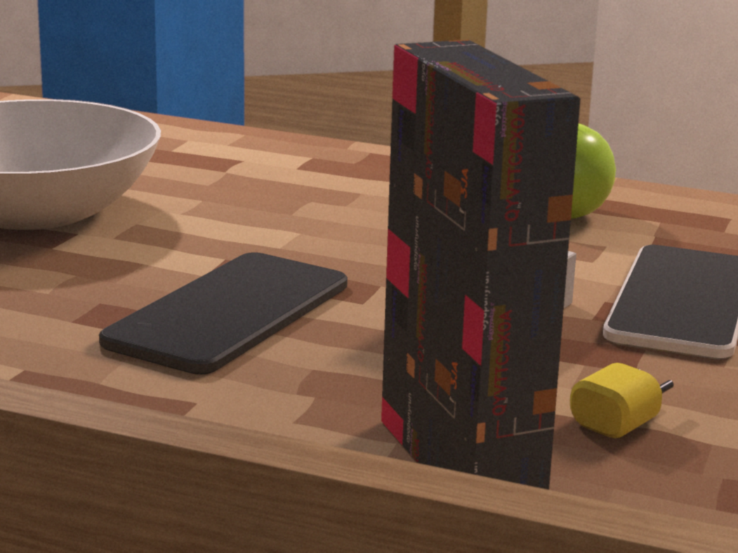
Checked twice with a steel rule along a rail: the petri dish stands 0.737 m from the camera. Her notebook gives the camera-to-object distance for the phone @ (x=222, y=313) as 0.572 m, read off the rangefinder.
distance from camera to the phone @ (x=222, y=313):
0.572 m
